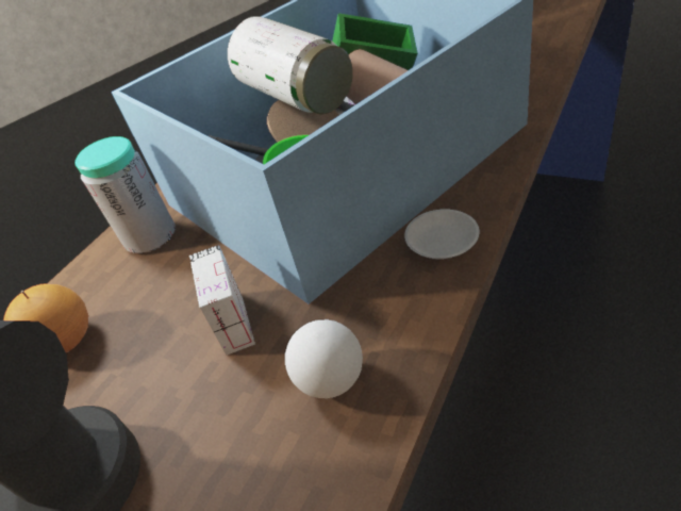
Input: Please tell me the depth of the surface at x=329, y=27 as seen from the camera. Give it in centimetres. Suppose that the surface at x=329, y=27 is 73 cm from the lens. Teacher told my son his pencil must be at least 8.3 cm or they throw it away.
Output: 73 cm
